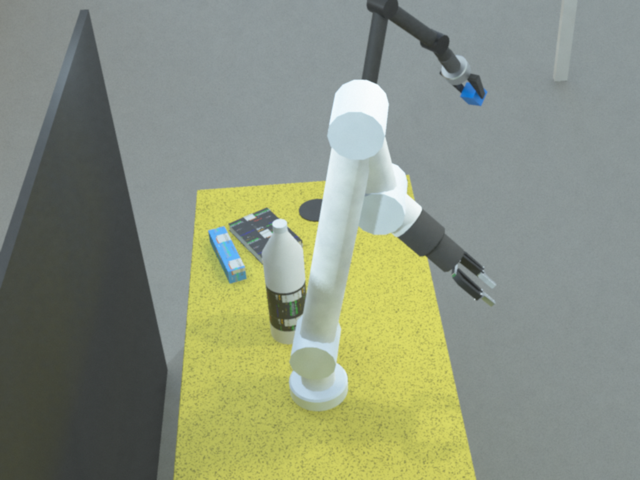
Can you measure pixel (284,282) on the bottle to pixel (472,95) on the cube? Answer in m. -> 0.94 m.
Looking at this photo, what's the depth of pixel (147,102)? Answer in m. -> 4.42 m.
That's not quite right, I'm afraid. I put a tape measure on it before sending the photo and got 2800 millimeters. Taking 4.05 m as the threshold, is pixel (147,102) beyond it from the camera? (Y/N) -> N.
